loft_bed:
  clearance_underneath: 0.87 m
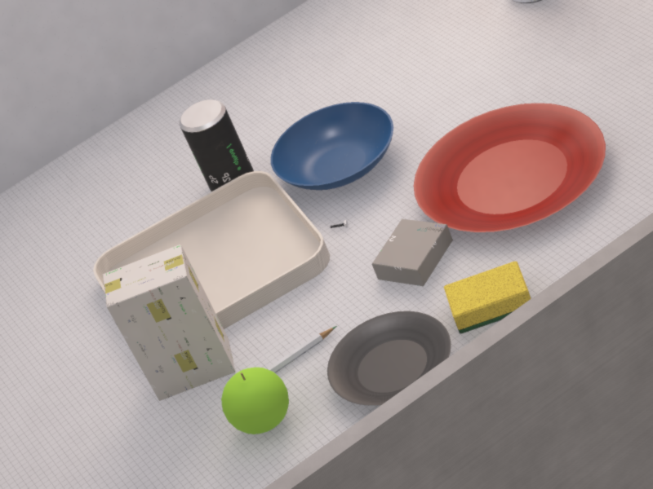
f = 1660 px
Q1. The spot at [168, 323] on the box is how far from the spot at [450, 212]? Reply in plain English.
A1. Looks like 0.39 m.

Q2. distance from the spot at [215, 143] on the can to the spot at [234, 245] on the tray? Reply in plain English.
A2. 0.14 m or so.

